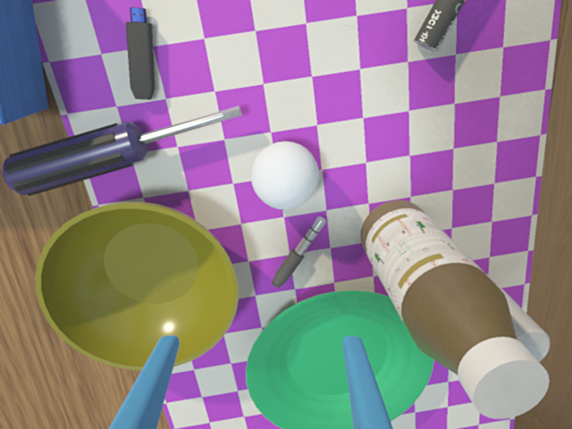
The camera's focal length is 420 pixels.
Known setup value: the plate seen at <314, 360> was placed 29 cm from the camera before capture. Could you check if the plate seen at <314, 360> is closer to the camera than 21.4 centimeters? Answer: no
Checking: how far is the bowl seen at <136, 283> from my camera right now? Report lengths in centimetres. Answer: about 25.5 centimeters
